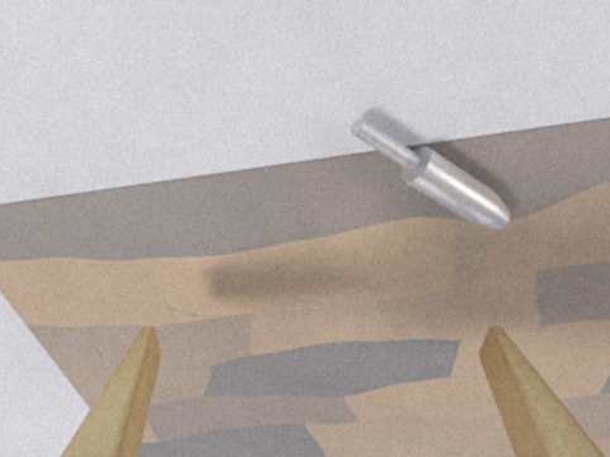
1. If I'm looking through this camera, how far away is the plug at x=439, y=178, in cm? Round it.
11 centimetres
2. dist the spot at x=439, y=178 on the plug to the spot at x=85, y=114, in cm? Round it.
8 centimetres
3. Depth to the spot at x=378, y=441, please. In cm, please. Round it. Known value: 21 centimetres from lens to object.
21 centimetres
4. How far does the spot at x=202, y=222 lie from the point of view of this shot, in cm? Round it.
13 centimetres
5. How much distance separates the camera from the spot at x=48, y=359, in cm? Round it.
17 centimetres
